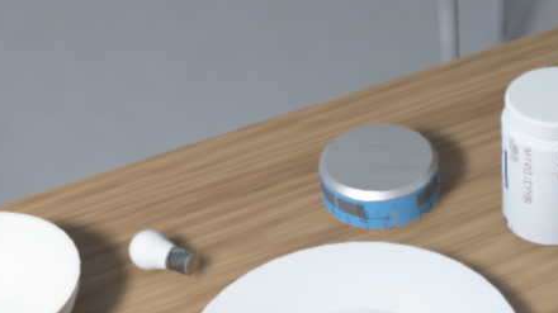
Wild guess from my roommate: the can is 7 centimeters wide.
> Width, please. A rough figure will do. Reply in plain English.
roughly 8 centimeters
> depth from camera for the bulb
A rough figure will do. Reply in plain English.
108 centimeters, roughly.
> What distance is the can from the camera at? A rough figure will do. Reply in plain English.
Roughly 111 centimeters.
